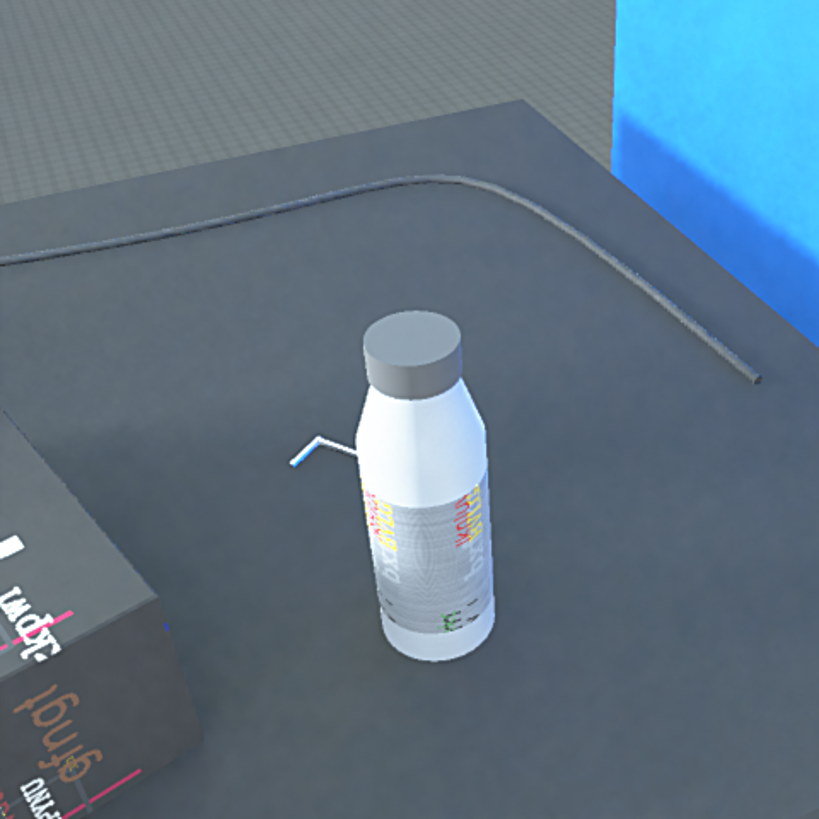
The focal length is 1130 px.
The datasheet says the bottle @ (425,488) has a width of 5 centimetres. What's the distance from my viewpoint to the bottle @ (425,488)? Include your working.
Actual size ≈ 5.0 cm (as stated)
Opposite edges: (365, 489), (487, 481)
Size in pixels = sqrt((487 - 365)^2 + (489 - 481)^2) = 122 px
Distance from the camera = focal length * actual size / size in pixels = 1130 * 5.0 / 122 = 46.3 cm
